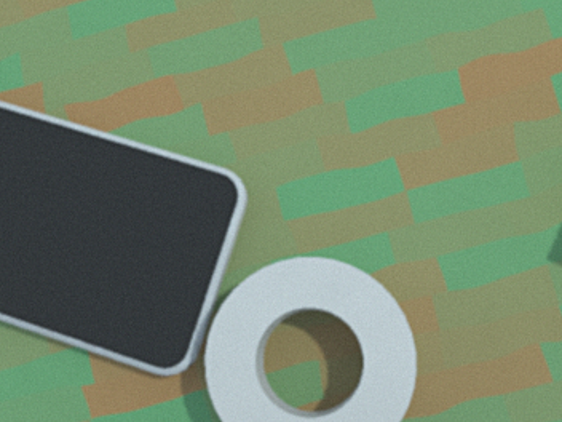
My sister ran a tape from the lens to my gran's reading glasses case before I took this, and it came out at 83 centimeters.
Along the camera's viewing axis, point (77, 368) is 25.3 centimeters out.
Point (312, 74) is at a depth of 26.2 centimeters.
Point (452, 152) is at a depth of 25.3 centimeters.
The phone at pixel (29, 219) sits 25.4 centimeters from the camera.
